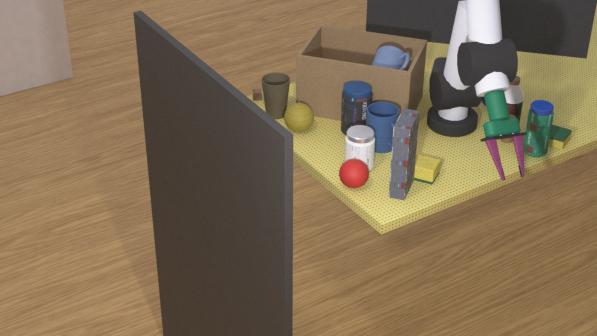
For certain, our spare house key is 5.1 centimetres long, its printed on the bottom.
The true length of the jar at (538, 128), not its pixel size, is 14 centimetres.
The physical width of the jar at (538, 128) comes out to 6 centimetres.
